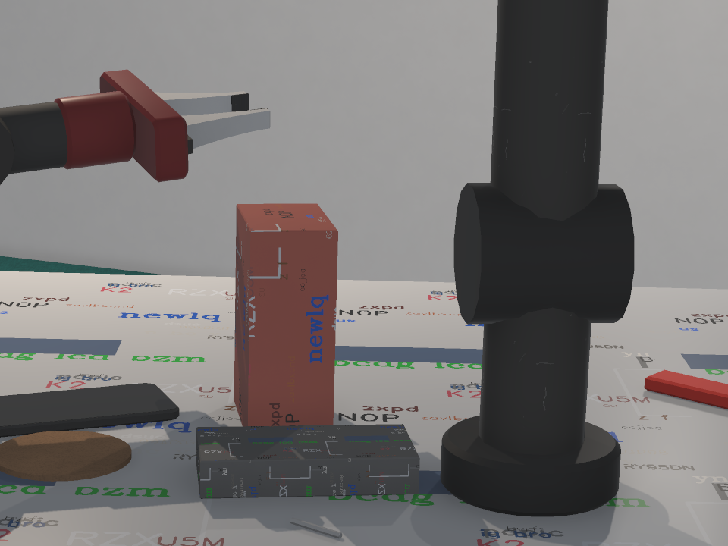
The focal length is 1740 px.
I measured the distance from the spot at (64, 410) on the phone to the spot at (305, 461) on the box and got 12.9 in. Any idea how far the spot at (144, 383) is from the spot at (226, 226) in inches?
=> 165.4 in
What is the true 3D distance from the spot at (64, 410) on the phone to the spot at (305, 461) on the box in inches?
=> 12.9 in
